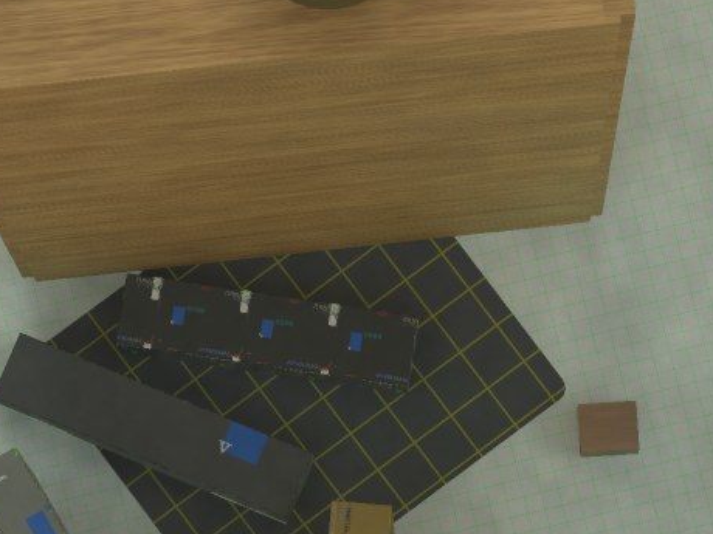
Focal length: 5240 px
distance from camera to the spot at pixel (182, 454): 3.27m.
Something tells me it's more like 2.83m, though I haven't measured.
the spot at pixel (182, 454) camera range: 3.27m.
